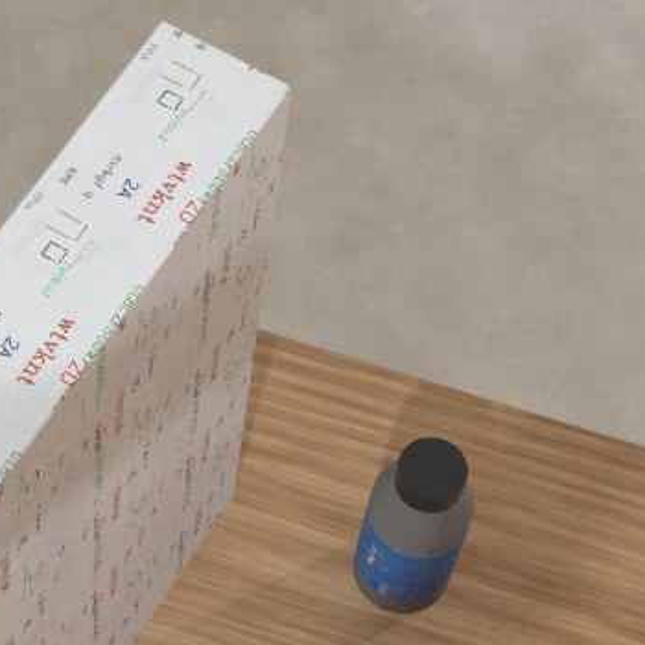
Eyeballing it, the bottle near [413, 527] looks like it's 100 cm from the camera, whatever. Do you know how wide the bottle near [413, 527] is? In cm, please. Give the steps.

Depth ≈ 97.3 cm
Edge pixels: (367, 511), (463, 538)
Size in the image = √((463 - 367)² + (538 - 511)²) = 100 px
Focal length ≈ 2230 px
True size = depth · size in the image / focal length = 97.3 · 100 / 2230 = 4.4 cm
